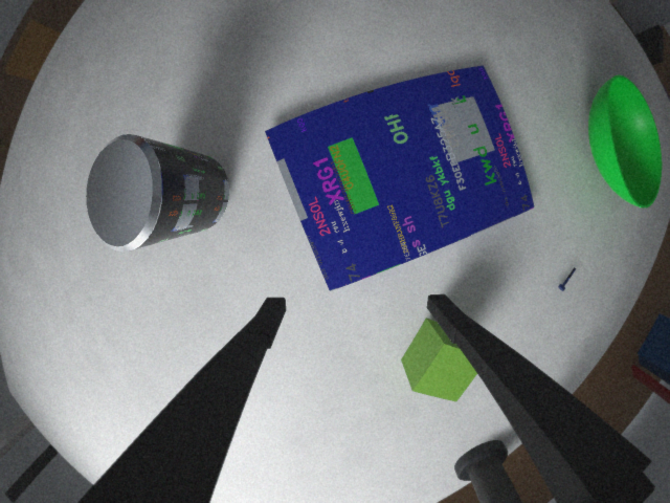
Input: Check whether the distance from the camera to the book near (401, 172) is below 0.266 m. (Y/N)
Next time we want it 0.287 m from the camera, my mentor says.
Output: Y
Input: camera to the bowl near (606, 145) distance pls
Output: 0.159 m
